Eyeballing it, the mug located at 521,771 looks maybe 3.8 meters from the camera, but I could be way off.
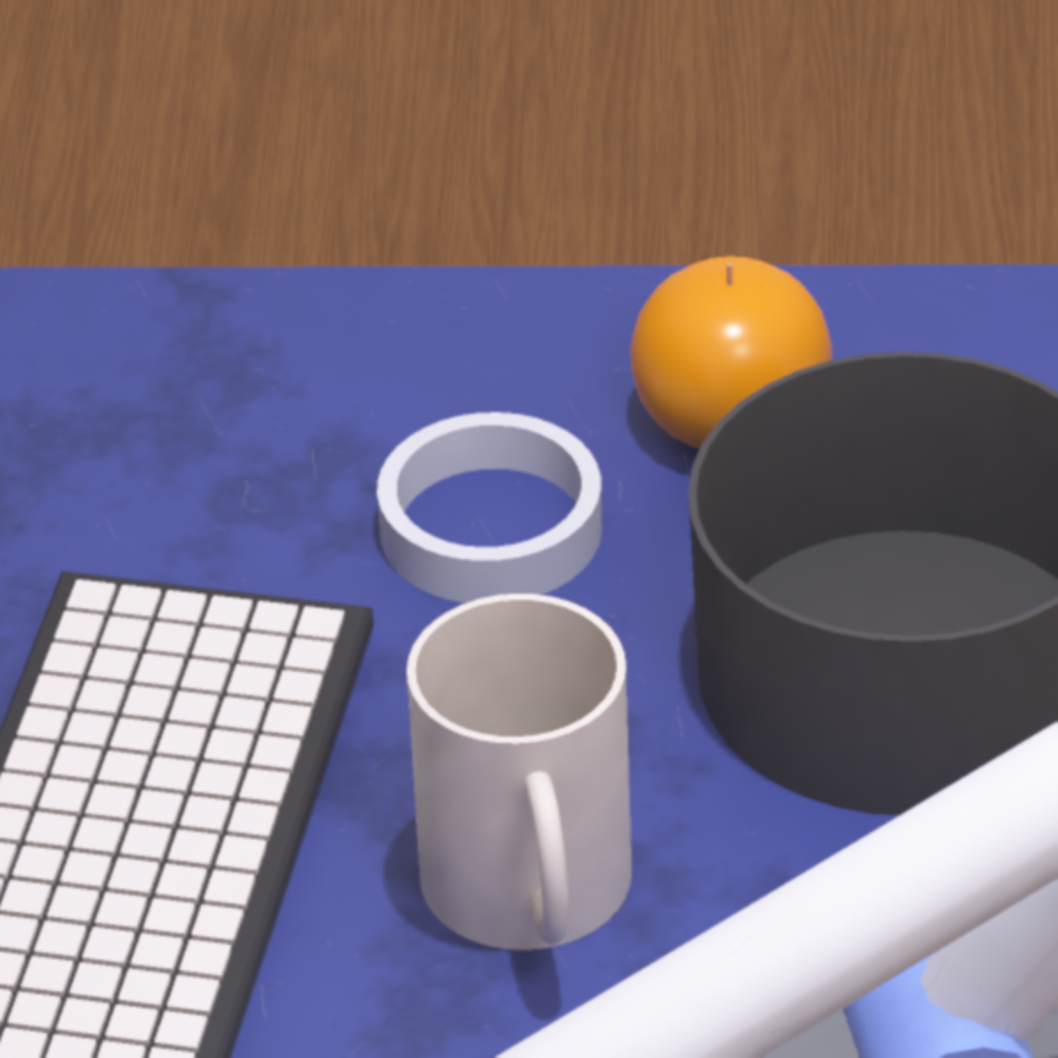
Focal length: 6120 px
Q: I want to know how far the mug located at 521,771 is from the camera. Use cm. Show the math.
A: Physical span ≈ 8.0 cm
Edge pixels: (415, 776), (626, 768)
Apparent span = √((626 − 415)² + (776 − 768)²) = 211 px
Distance = focal length × physical span ÷ apparent span = 6120 × 8.0 ÷ 211 = 232.0 cm
